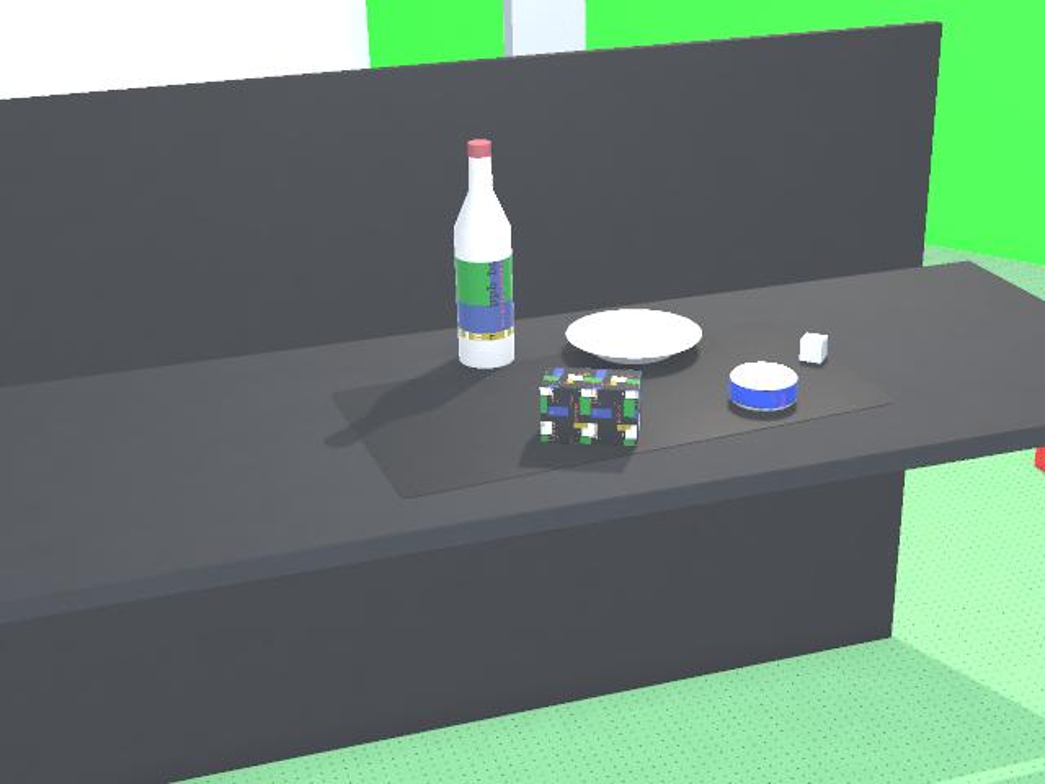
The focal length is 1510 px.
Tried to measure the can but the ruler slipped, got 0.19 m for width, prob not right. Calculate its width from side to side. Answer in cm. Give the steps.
Depth ~ 189.2 cm
Endpoints: (730, 387), (795, 387)
Span in pixels = 795 - 730 = 65 px
Actual span = depth * span in pixels / focal length = 189.2 * 65 / 1510 = 8.1 cm
